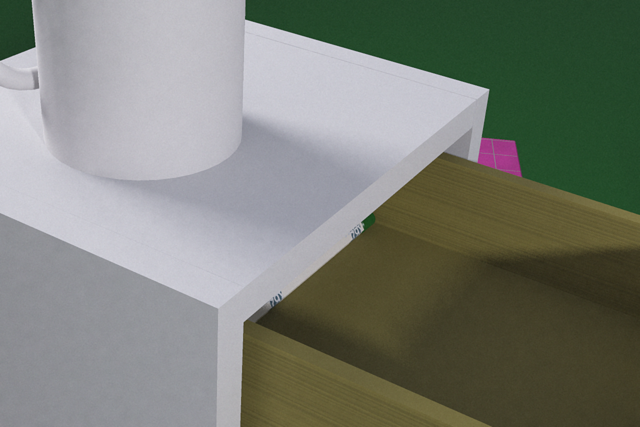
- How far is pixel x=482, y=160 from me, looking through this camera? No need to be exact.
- It's roughly 142 cm from the lens.
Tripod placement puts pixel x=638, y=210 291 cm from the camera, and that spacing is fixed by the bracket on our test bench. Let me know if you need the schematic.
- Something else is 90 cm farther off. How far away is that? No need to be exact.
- It works out to 381 cm.
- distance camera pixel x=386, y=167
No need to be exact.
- 45 cm.
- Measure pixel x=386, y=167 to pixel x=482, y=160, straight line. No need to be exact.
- Straight line: 99 cm.
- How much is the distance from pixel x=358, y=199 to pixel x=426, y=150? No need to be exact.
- I get 7 cm.
